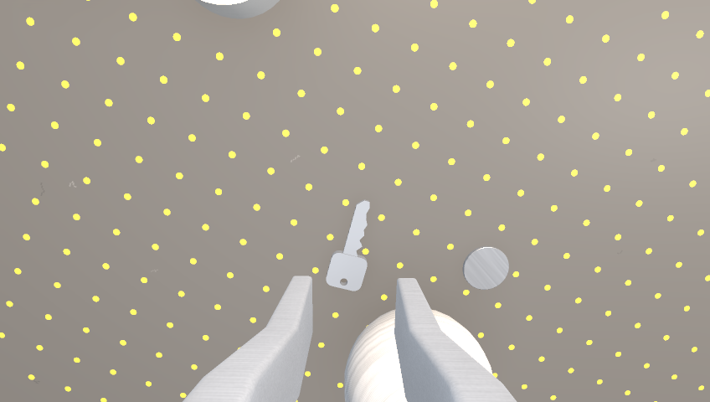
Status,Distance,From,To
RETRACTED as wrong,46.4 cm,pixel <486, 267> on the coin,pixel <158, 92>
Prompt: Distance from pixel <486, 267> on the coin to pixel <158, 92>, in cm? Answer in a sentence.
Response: In the real scene, pixel <486, 267> on the coin and pixel <158, 92> are separated by 18 cm, point to point.

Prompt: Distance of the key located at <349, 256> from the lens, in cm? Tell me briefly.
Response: The key located at <349, 256> sits 17.7 cm from the camera.

